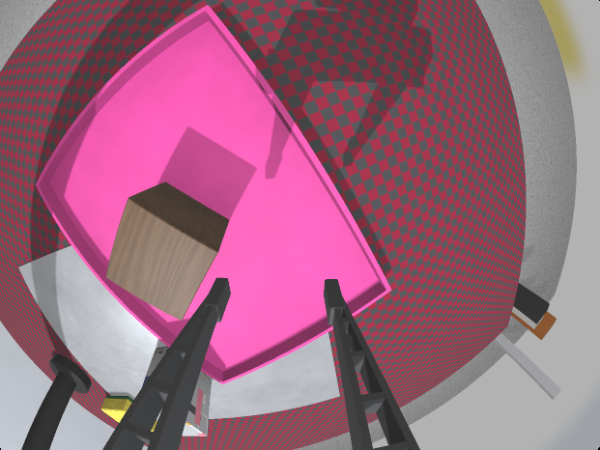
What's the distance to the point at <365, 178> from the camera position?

20 cm

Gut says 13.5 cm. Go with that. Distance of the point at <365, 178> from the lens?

20 cm

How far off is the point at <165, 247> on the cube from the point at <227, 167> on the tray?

8.1 cm

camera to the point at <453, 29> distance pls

16 cm

